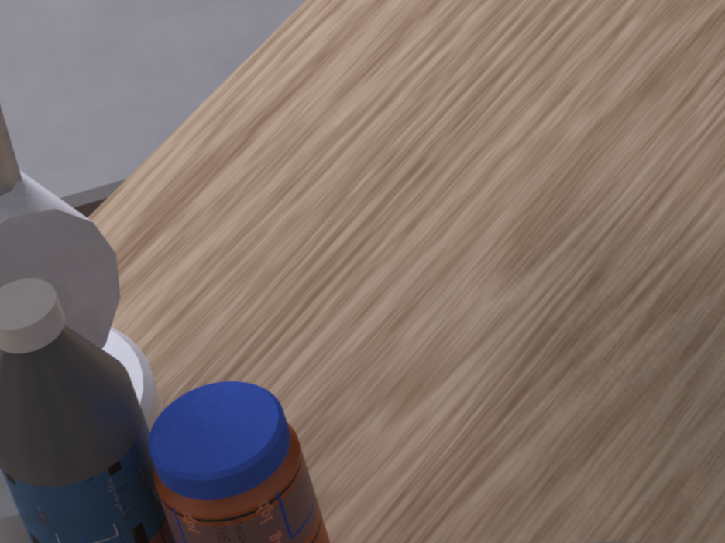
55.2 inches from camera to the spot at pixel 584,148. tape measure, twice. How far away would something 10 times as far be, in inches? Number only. 552
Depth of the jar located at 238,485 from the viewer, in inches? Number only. 43.9
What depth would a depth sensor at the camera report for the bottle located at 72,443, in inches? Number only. 44.3
